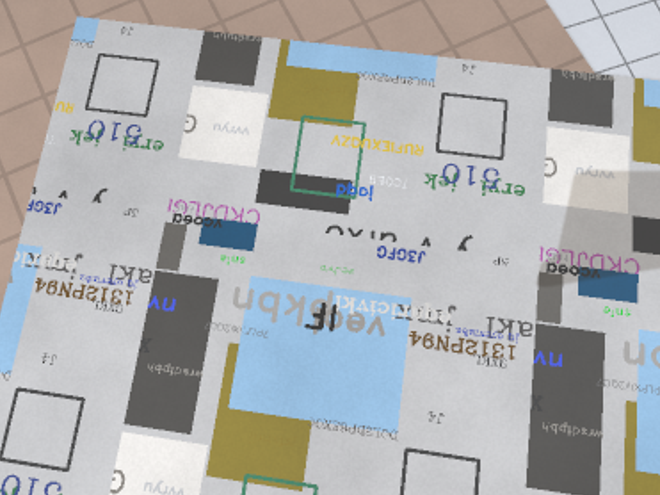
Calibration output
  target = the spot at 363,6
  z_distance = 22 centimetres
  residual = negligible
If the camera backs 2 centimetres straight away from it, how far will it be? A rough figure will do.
24 centimetres.
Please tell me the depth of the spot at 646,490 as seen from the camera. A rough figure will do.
Roughly 18 centimetres.
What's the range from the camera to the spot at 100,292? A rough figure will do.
Roughly 19 centimetres.
